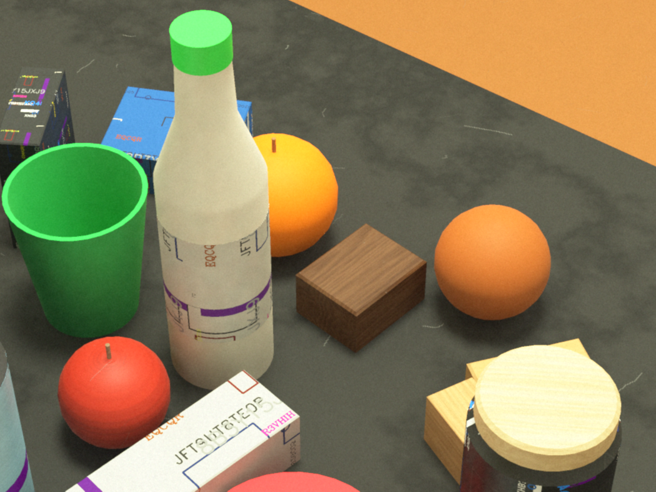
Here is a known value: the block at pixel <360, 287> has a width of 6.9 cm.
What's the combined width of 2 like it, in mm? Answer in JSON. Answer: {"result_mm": 138}
